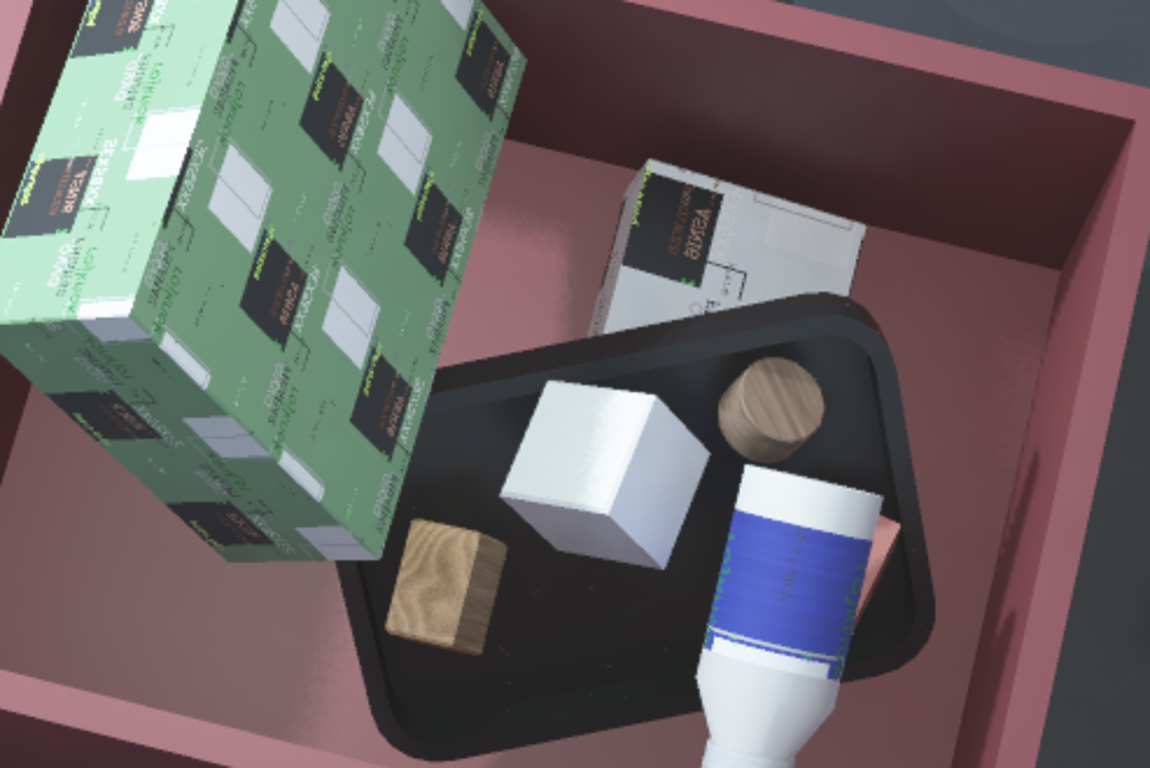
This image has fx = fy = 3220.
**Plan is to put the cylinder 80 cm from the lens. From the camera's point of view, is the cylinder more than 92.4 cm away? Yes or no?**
Yes

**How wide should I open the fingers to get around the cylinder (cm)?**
3.6 cm

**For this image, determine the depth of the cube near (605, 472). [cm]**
106.8 cm

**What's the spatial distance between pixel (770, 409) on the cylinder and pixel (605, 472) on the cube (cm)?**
7 cm

